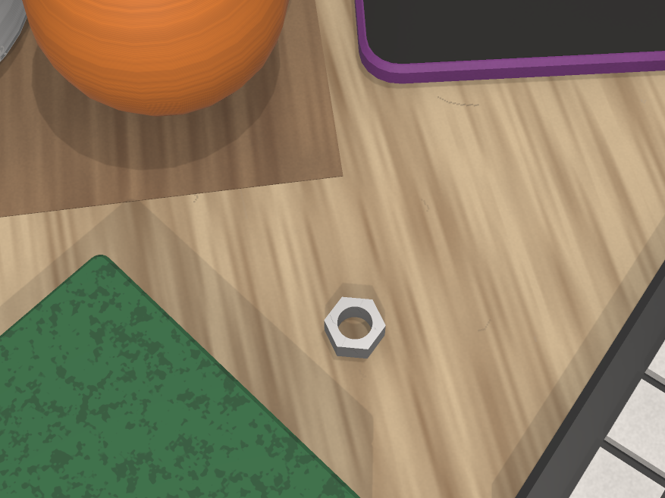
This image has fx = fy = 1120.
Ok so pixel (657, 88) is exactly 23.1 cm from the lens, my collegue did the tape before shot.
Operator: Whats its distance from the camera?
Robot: It's 23.1 cm away.
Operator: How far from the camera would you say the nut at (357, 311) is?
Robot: Depth: 20.7 cm.
